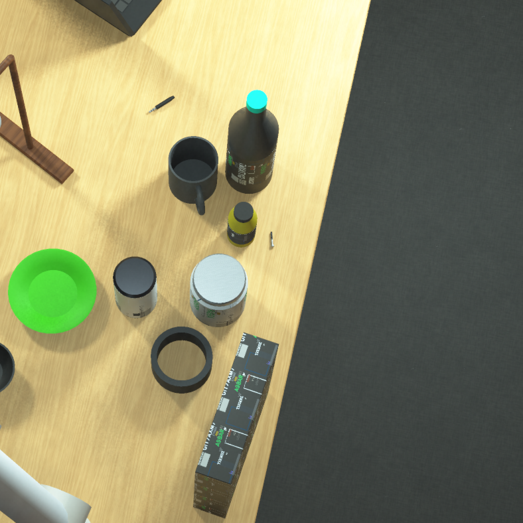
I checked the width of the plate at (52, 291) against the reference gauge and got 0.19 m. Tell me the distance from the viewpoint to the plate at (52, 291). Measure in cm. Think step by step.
True span ≈ 19.0 cm (as stated)
Opposite edges: (8, 291), (95, 291)
Apparent span = 95 - 8 = 87 px
Focal length ≈ 1730 px
Distance = focal length × true span / apparent span = 1730 × 19.0 / 87 = 377.8 cm
